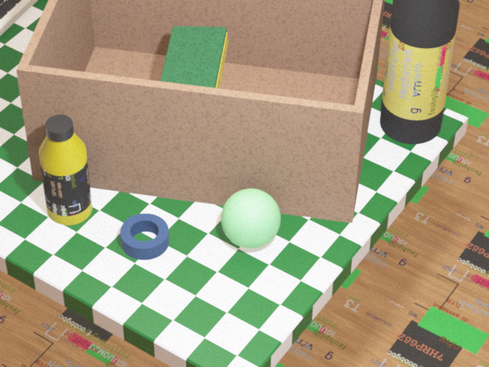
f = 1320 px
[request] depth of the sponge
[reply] 1.58 m
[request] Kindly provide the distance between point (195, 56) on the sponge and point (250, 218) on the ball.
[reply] 0.25 m
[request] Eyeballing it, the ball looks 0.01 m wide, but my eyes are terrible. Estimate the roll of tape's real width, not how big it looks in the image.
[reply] 0.05 m
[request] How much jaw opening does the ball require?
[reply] 0.07 m
